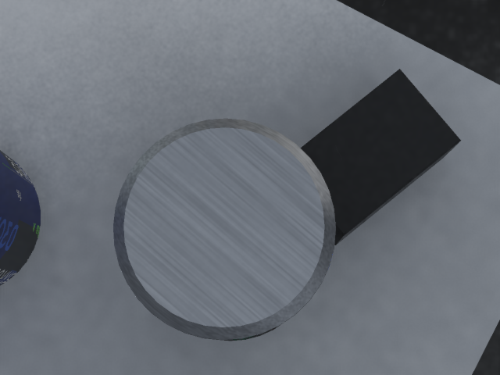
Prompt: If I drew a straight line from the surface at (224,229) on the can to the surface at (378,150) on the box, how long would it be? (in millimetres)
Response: around 100 mm

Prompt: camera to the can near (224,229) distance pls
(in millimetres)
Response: around 333 mm

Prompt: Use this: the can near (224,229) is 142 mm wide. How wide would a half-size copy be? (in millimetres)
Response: 71 mm

